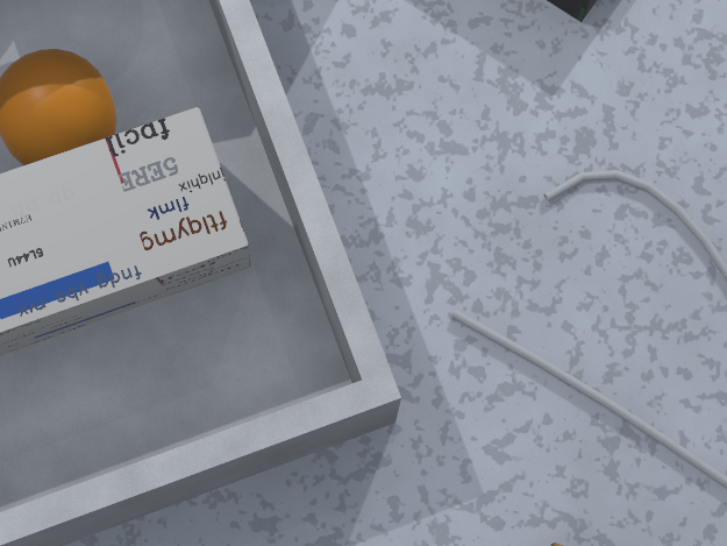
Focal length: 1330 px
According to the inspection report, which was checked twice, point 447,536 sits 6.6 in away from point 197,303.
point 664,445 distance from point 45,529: 11.6 in
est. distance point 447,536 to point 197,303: 6.6 in
